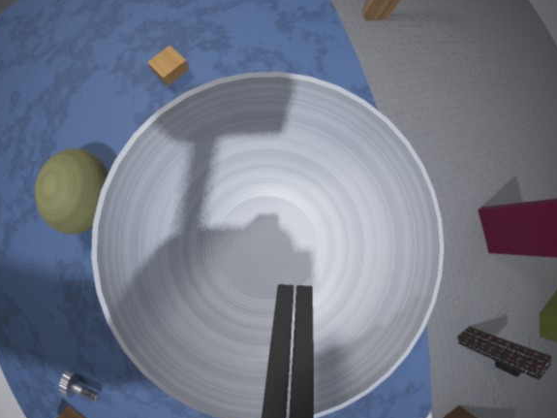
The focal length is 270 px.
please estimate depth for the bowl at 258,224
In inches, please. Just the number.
7.3
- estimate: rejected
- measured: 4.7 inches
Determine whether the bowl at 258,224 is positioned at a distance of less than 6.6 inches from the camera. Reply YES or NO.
YES
